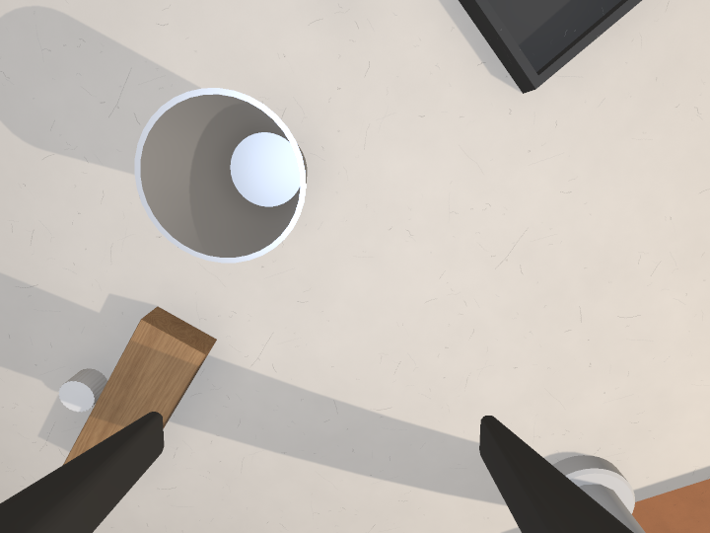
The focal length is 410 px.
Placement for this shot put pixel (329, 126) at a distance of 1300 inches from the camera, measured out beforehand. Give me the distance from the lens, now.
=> About 12.4 inches, going by the photo. Is 1300 inches a typo?
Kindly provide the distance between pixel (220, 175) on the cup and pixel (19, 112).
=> Approximately 6.6 inches.
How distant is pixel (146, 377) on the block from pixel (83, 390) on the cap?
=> roughly 2.6 inches
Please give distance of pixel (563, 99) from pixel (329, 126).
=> Approximately 7 inches.
